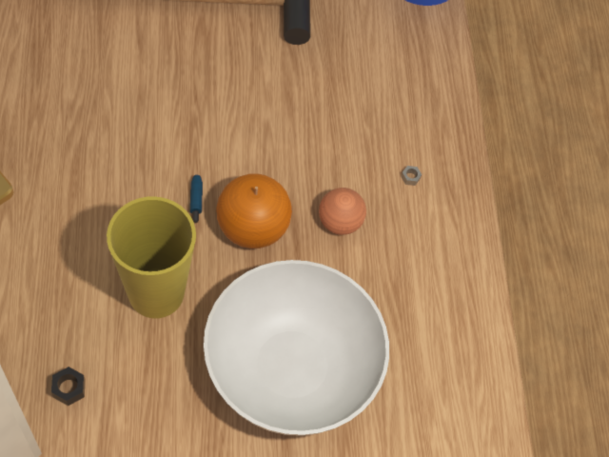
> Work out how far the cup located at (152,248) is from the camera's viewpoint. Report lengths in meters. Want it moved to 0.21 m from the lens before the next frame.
0.888 m
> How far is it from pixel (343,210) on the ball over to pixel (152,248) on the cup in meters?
0.17 m
